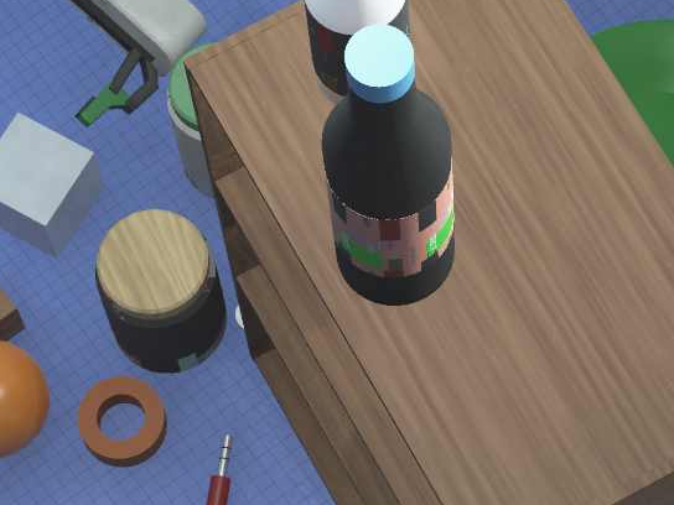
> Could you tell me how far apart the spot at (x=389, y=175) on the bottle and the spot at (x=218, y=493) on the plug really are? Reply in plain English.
~0.62m
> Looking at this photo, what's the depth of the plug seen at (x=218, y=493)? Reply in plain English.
1.93m or so.
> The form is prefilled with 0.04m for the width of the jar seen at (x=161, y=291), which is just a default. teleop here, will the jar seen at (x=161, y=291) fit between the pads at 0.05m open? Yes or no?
No
